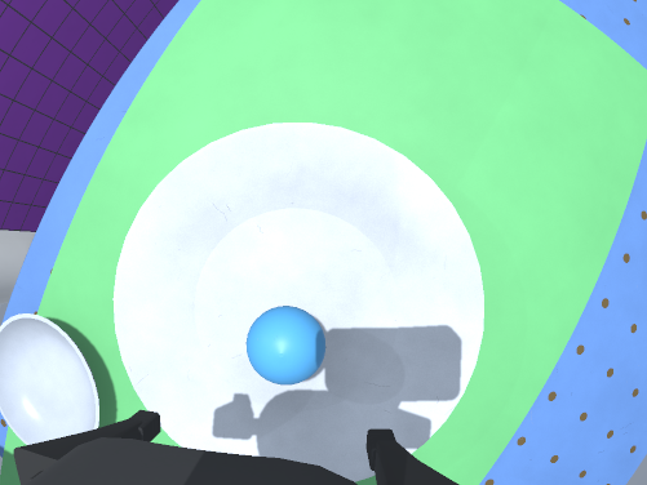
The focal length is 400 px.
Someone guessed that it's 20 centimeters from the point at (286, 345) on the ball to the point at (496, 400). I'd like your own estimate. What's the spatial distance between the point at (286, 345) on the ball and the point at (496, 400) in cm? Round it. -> 15 centimeters
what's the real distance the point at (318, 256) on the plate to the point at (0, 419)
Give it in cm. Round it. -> 31 centimeters
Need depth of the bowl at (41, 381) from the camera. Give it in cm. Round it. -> 23 centimeters
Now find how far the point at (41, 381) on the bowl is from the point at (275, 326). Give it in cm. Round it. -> 20 centimeters
